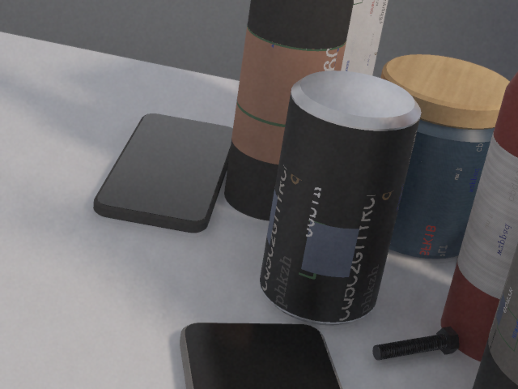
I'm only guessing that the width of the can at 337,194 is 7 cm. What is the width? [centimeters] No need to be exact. Approximately 6 cm.
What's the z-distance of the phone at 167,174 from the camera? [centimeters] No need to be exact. Approximately 62 cm.
